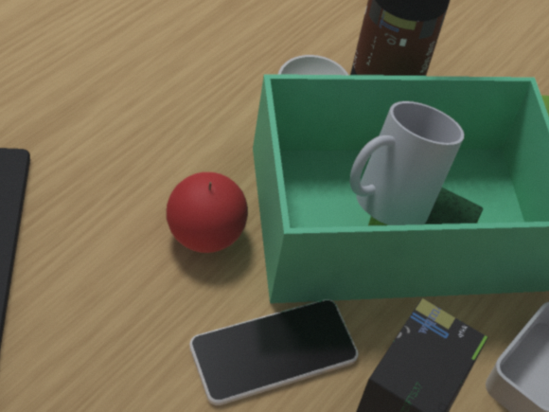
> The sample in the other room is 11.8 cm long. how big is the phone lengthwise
14.9 cm
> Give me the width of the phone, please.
7.2 cm
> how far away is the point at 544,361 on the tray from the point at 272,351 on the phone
27.5 cm
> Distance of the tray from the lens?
102.7 cm
